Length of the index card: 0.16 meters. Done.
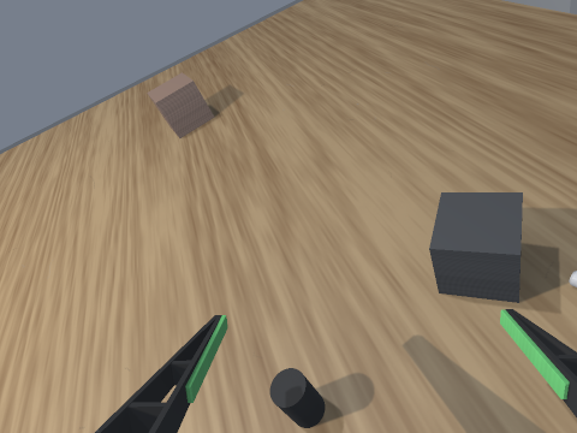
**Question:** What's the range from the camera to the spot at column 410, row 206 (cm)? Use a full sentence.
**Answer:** The spot at column 410, row 206 sits 24.7 cm from the camera.

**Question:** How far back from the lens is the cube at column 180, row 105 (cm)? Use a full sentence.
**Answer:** The cube at column 180, row 105 sits 43.6 cm from the camera.

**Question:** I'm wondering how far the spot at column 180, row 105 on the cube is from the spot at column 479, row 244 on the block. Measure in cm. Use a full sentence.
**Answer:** The distance from the spot at column 479, row 244 on the block to the spot at column 180, row 105 on the cube is 36.3 cm.

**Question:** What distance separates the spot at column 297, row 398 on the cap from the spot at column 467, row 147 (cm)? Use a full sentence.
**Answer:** Going straight from the spot at column 297, row 398 on the cap to the spot at column 467, row 147 covers 20.2 cm.

